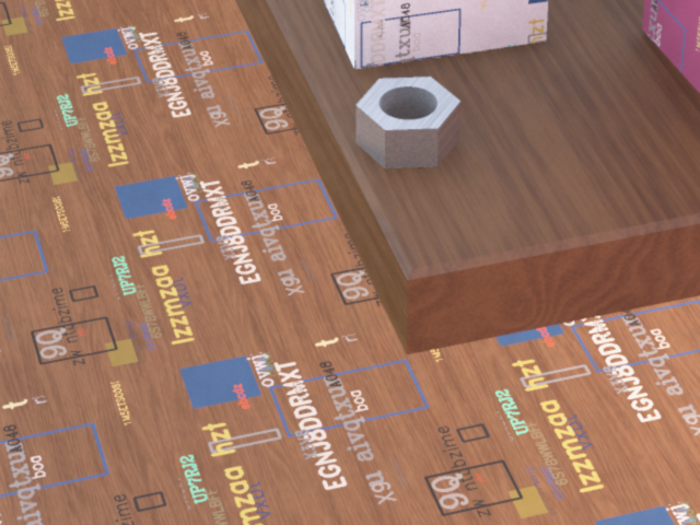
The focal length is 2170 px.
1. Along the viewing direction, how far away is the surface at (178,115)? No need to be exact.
around 223 centimeters
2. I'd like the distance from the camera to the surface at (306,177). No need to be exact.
around 214 centimeters
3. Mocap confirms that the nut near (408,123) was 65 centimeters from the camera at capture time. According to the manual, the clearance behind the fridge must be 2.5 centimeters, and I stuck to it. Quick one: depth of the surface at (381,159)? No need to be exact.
around 66 centimeters
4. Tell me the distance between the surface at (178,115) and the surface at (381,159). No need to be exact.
around 175 centimeters
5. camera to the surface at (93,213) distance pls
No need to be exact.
around 225 centimeters
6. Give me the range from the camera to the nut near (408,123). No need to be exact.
65 centimeters
